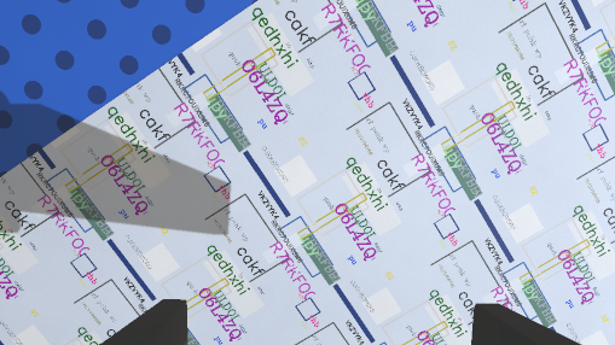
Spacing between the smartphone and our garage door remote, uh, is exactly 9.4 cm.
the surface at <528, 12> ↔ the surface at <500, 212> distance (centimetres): 6.8
